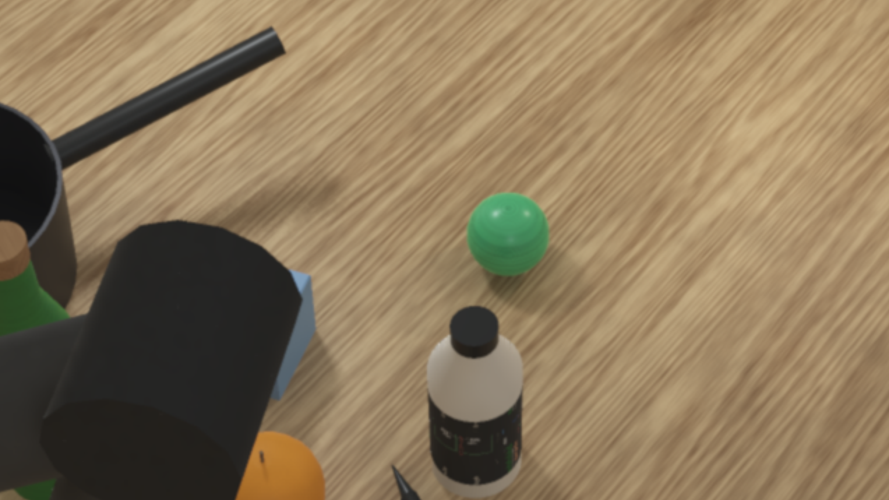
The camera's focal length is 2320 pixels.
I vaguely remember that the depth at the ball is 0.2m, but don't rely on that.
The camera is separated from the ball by 1.6m.
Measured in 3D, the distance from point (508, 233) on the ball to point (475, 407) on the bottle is 0.2m.
